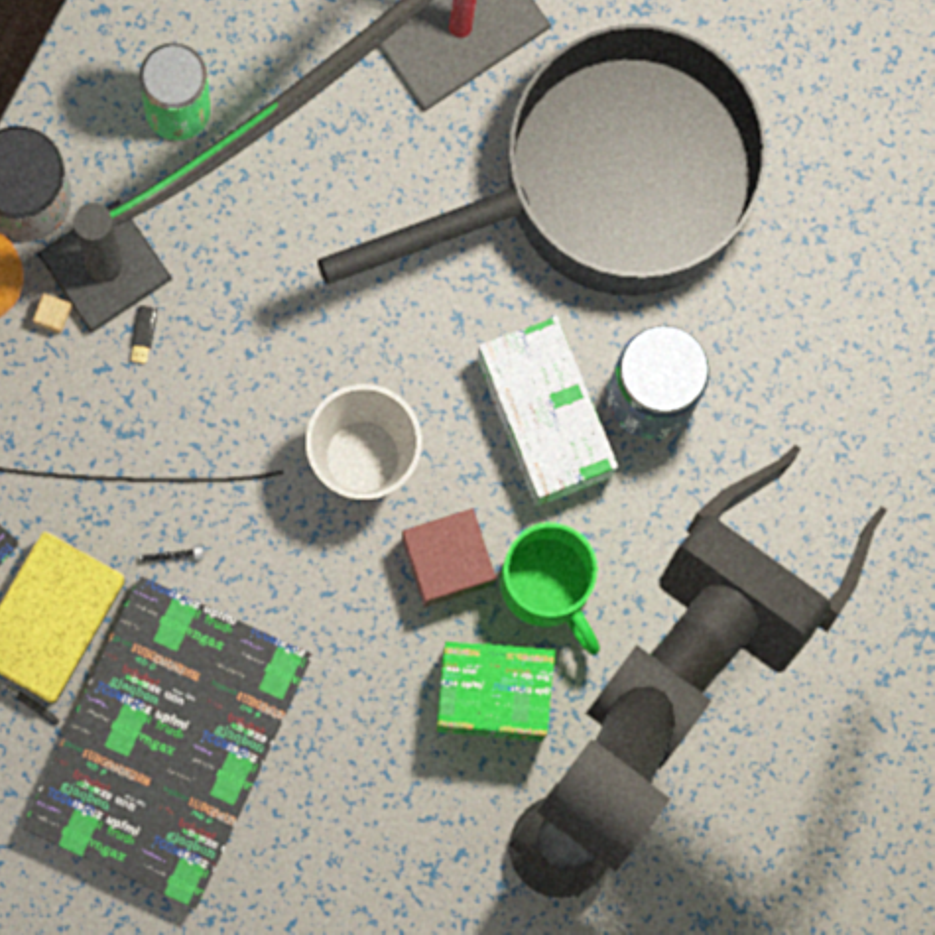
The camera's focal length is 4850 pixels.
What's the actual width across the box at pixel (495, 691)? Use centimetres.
Around 8 cm.

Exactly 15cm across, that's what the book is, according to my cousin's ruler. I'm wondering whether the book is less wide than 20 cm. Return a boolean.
True

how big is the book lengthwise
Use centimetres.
Around 22 cm.

